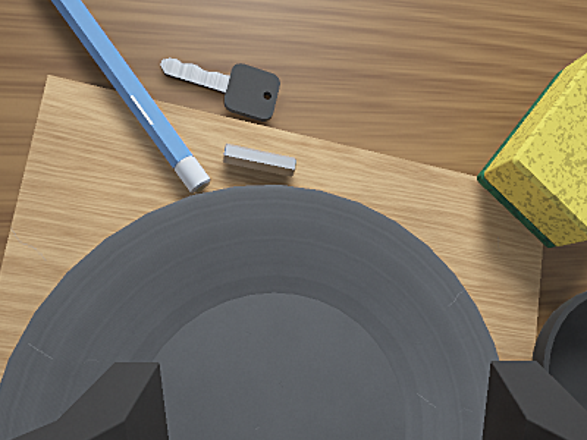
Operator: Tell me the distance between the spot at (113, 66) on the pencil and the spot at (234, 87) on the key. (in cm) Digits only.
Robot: 5.3
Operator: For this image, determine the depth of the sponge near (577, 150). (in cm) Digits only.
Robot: 24.1
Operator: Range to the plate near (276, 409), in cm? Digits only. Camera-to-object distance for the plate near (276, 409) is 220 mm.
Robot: 22
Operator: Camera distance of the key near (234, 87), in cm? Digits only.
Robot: 24.8
